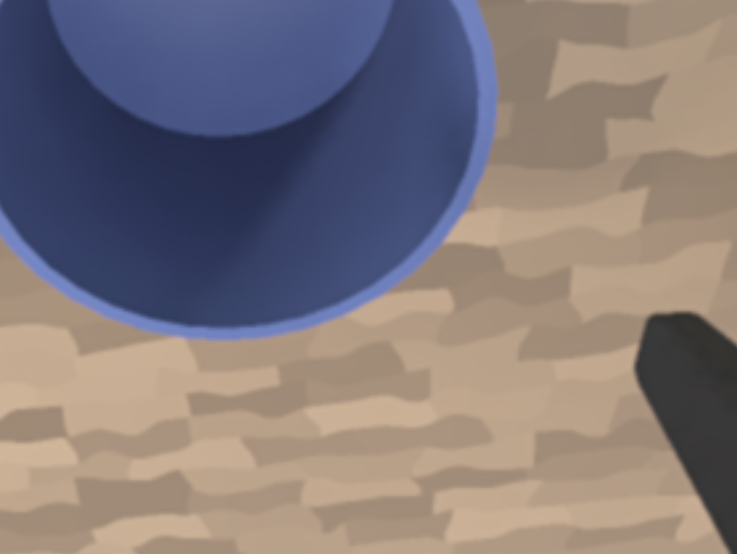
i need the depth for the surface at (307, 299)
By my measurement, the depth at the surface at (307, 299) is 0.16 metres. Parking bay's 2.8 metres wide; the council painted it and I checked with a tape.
0.16 metres

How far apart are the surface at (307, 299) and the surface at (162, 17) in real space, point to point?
approximately 0.075 metres

